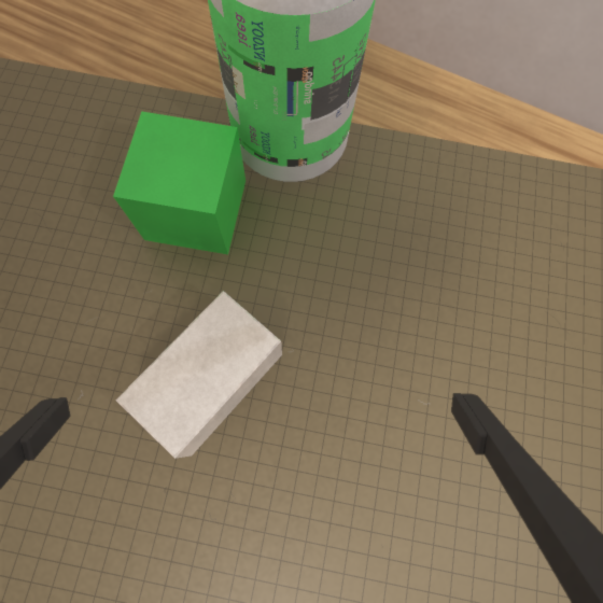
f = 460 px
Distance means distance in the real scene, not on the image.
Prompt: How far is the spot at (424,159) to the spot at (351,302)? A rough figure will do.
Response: The distance is about 10 centimetres.

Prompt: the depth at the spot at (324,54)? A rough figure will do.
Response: I'd estimate 18 centimetres.

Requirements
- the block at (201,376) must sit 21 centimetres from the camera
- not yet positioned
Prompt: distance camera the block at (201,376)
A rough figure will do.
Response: 19 centimetres, roughly.

